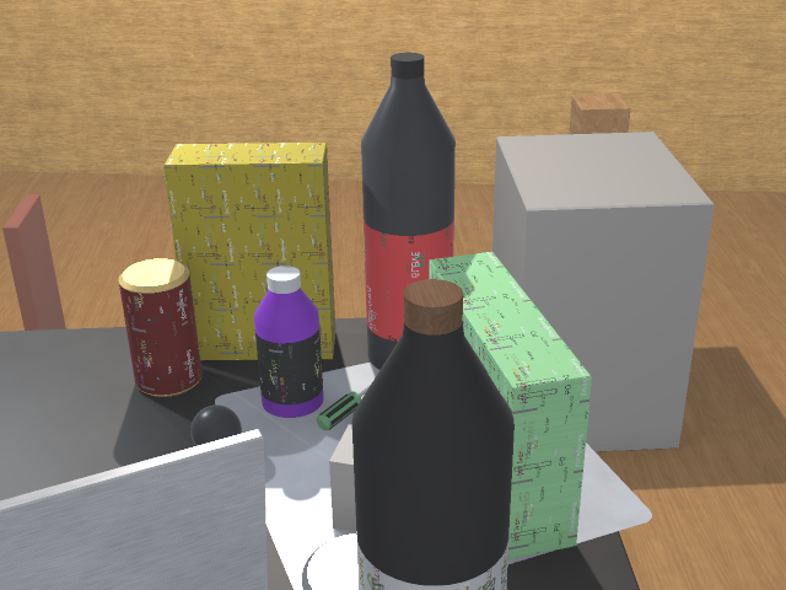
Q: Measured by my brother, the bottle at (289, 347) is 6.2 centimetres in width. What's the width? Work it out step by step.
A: Real size ≈ 6.2 cm, as given
No estimate is needed, so the answer is 6.2 cm.
